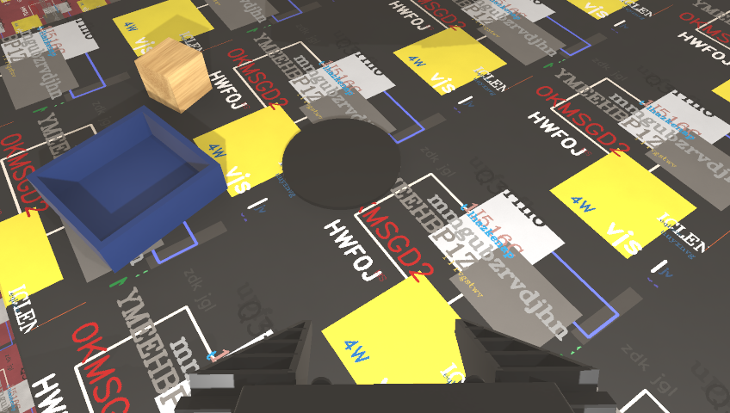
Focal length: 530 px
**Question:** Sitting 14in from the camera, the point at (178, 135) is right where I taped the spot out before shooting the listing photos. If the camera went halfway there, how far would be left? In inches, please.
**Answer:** 7

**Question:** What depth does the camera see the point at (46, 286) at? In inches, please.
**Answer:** 12

